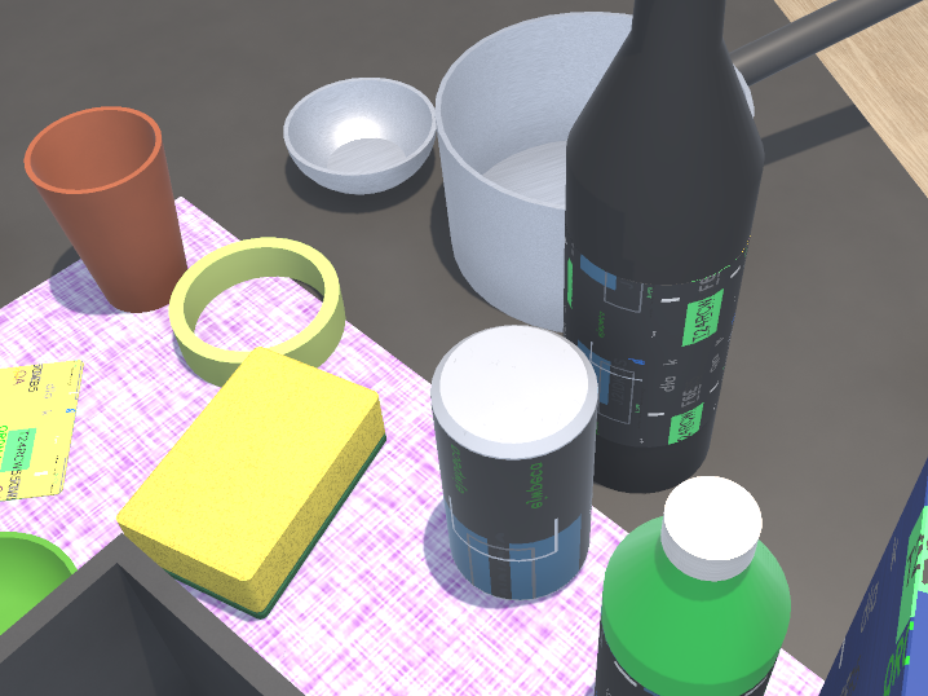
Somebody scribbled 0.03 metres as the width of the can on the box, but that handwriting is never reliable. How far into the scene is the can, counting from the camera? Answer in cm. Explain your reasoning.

Actual span ≈ 6.2 cm
Endpoints: (440, 462), (593, 462)
Apparent span = 593 - 440 = 153 px
Focal length ≈ 1110 px
Distance from the camera = focal length · actual span / apparent span = 1110 · 6.2 / 153 = 45.0 cm
